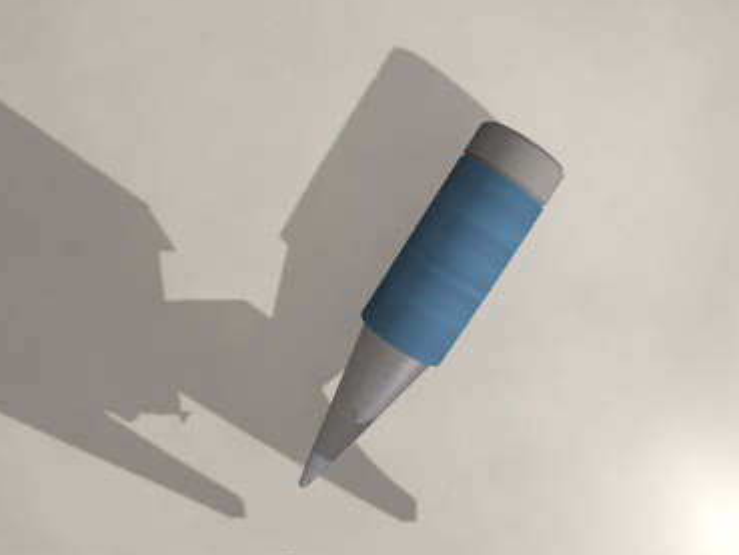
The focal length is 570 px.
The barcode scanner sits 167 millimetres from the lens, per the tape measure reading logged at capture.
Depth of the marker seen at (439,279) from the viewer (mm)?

102 millimetres

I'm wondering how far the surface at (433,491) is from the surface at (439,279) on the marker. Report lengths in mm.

60 millimetres

